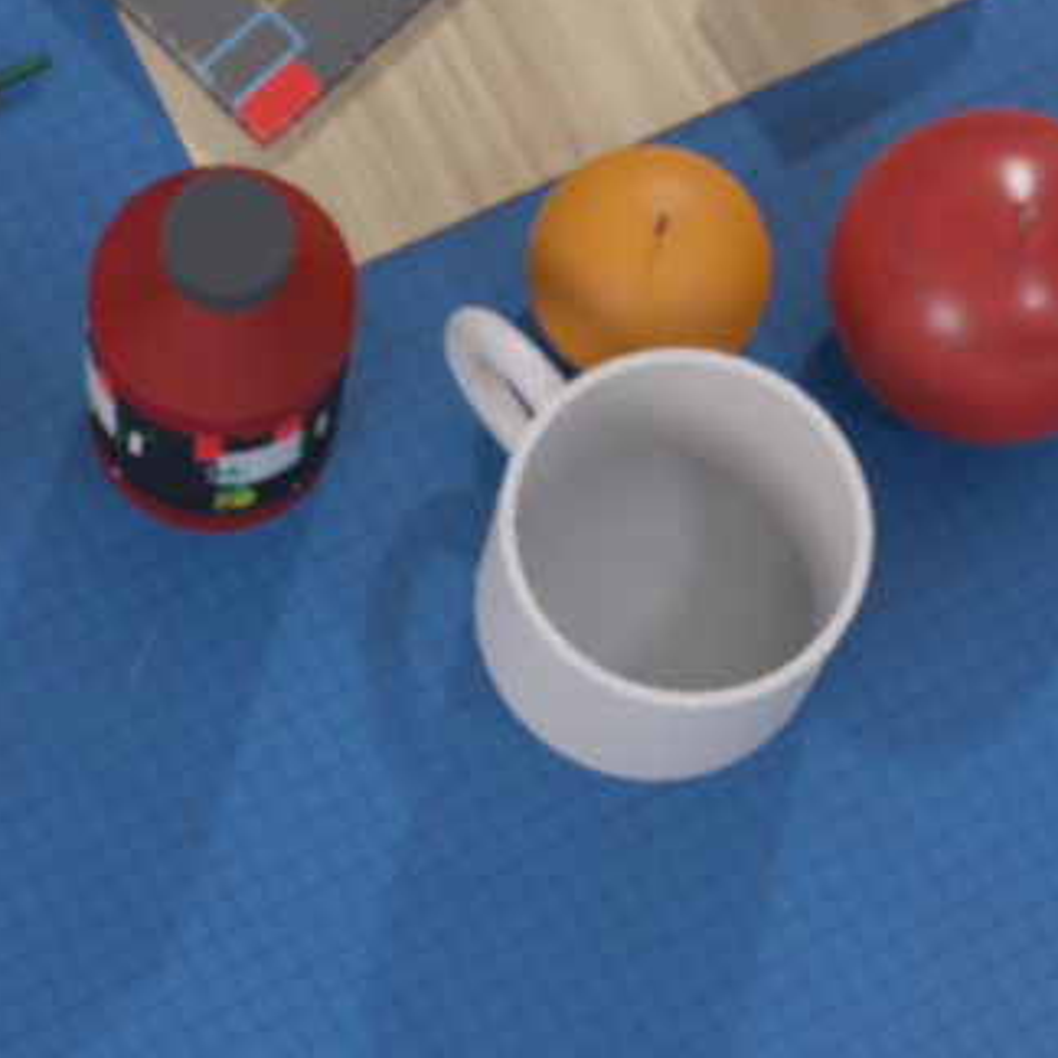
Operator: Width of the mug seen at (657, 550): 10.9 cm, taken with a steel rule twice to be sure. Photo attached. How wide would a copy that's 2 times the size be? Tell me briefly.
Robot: It works out to 21.8 cm.
